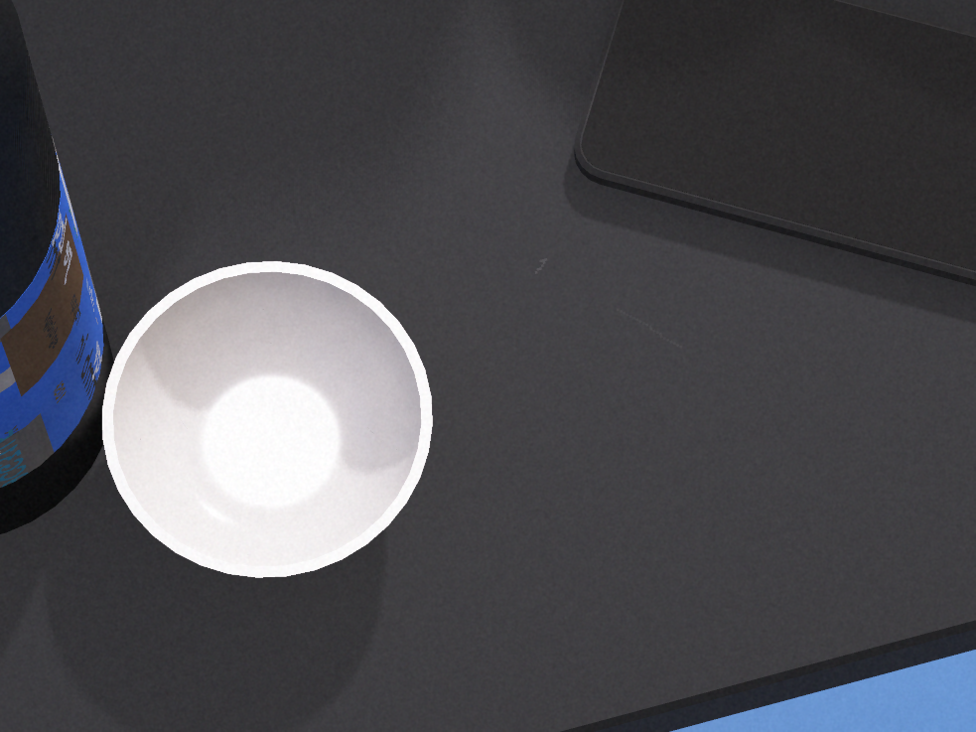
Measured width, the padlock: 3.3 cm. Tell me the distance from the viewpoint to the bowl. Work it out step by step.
True size ≈ 8.9 cm
Opposite edges: (102, 419), (431, 419)
Size in pixels = 431 − 102 = 329 px
Focal length ≈ 4010 px
Depth = focal length × true size / size in pixels = 4010 × 8.9 / 329 = 108.5 cm
